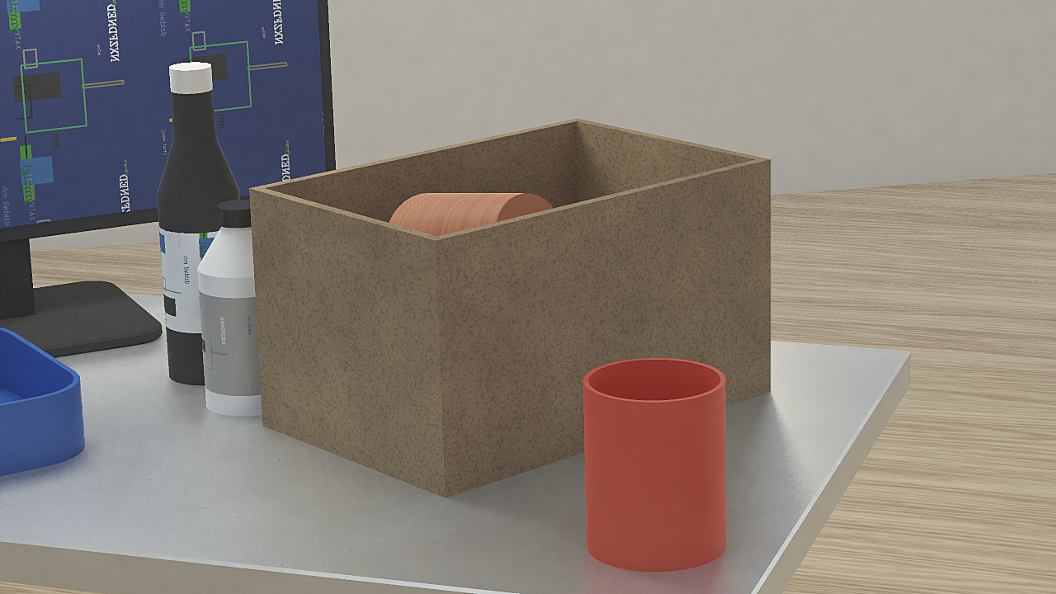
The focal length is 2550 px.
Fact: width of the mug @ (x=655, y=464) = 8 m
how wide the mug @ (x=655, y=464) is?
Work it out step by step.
8 m can't be right, so I'll go by the picture.
Distance from the camera ≈ 150.3 cm
Edges: (585, 464), (725, 464)
Apparent span = 725 − 585 = 140 px
True span = distance from the camera × apparent span ÷ focal length = 150.3 × 140 ÷ 2550 = 8.3 cm
